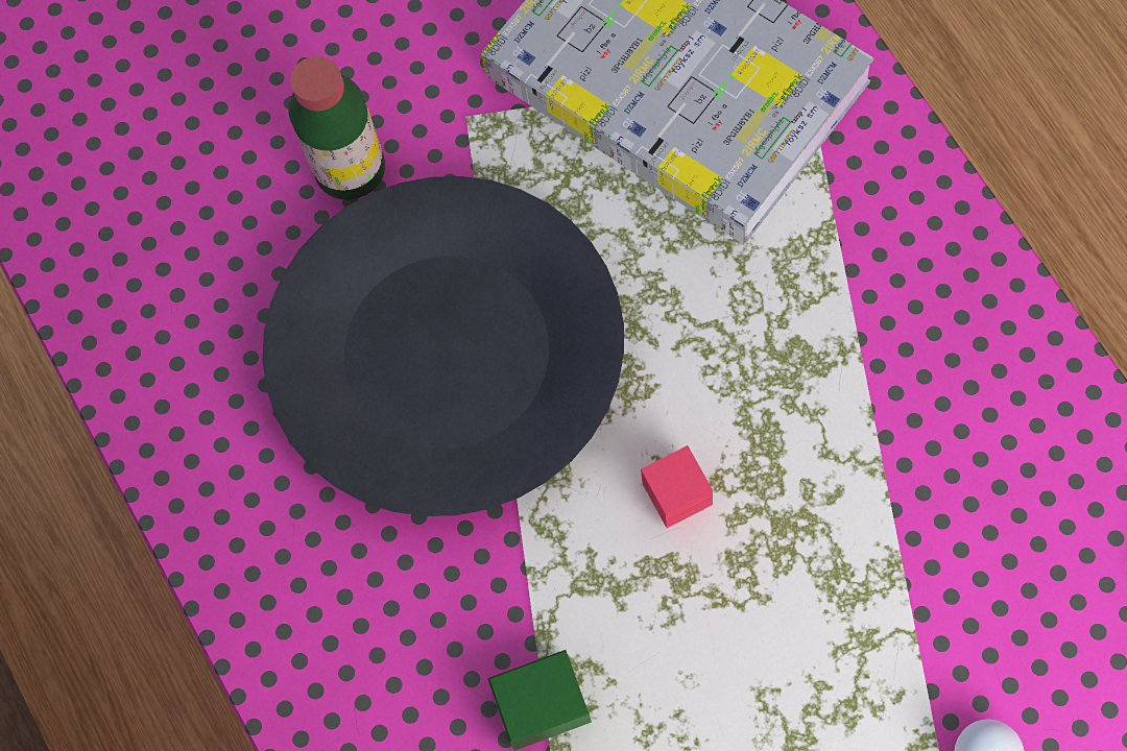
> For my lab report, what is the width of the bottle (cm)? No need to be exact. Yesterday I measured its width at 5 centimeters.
5 centimeters
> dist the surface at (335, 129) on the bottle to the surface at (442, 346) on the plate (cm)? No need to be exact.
17 centimeters
